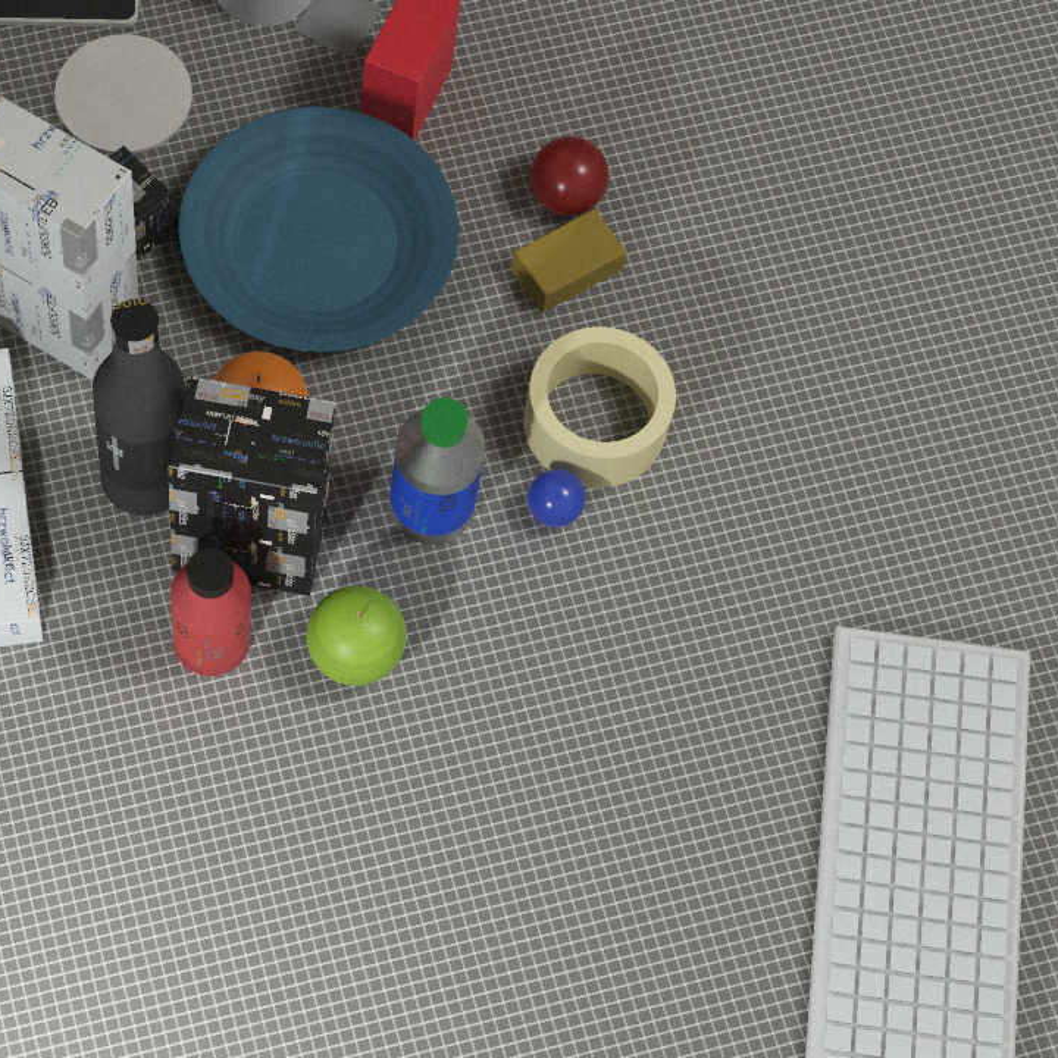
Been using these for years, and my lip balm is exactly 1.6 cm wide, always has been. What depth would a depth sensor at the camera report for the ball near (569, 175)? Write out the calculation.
True size ≈ 5.6 cm
Endpoints: (529, 175), (609, 175)
Size in the image = 609 - 529 = 80 px
Focal length ≈ 2990 px
Distance = focal length × true size / size in the image = 2990 × 5.6 / 80 = 209.3 cm
